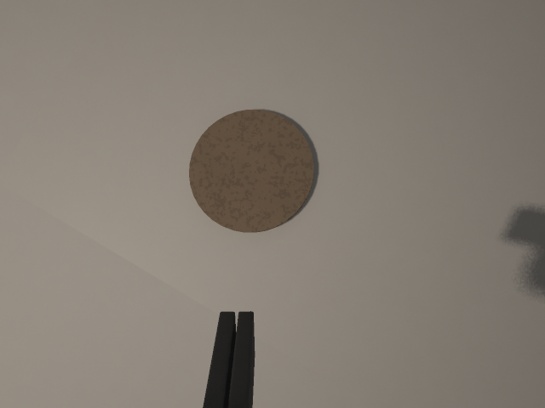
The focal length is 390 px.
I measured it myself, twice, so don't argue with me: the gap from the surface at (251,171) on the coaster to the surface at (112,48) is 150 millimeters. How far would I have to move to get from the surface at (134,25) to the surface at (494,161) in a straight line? It comes to 283 millimeters.
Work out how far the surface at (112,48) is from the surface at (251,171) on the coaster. It comes to 150 millimeters.
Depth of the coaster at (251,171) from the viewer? It's 276 millimeters away.
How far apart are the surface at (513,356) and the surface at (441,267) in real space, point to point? I get 68 millimeters.
